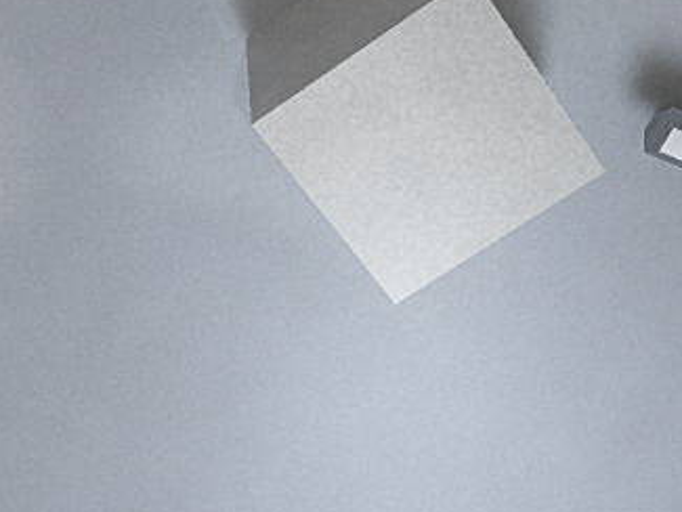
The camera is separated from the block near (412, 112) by 16 centimeters.
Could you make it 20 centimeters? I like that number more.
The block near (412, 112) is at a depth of 16 centimeters.
